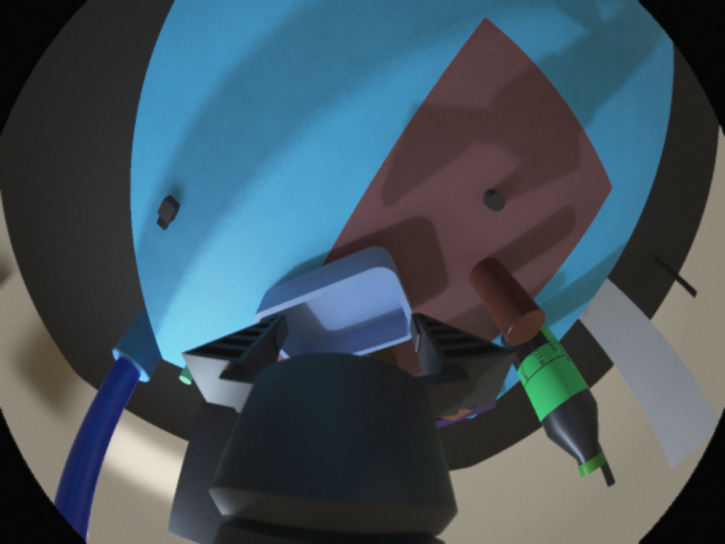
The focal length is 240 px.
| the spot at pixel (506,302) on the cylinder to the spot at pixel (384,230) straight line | 10.9 cm |
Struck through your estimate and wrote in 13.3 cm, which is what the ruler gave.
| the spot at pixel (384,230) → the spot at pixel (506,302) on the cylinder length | 13.3 cm |
